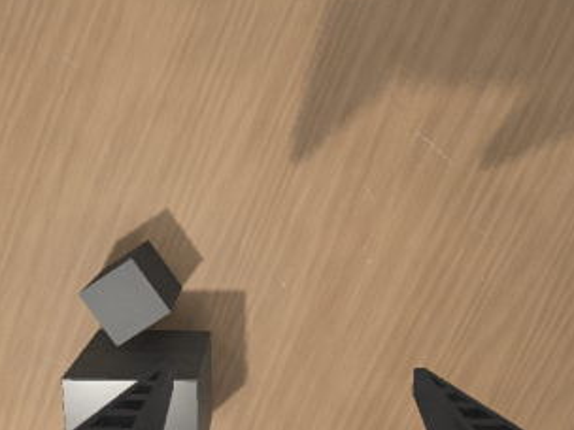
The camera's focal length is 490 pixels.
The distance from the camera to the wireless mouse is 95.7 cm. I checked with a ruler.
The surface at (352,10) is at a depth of 19.8 cm.
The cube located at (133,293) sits 19.4 cm from the camera.
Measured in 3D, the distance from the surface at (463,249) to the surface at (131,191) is 14.8 cm.
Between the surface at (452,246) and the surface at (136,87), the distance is 15.3 cm.
